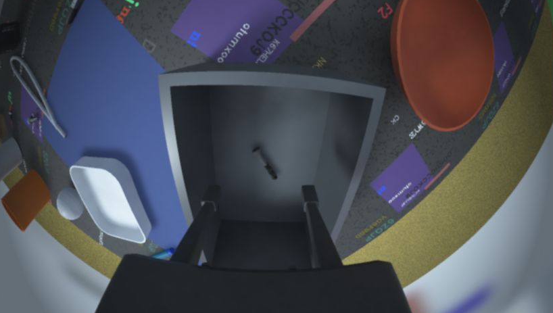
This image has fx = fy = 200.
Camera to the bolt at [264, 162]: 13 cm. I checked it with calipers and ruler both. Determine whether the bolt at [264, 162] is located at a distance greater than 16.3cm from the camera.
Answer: no
